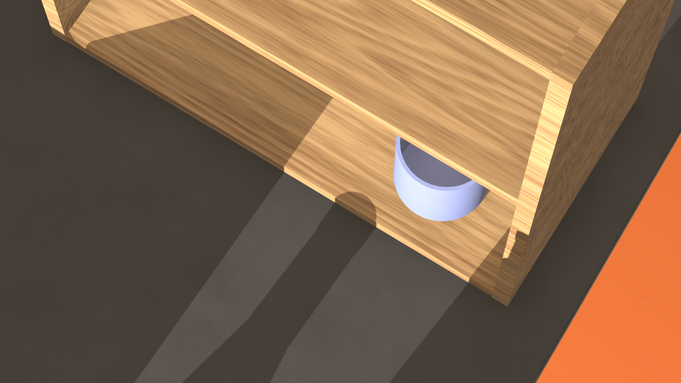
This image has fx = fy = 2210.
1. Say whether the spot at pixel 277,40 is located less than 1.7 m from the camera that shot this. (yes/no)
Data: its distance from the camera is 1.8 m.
no
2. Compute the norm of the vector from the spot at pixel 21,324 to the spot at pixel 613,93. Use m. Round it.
0.6 m
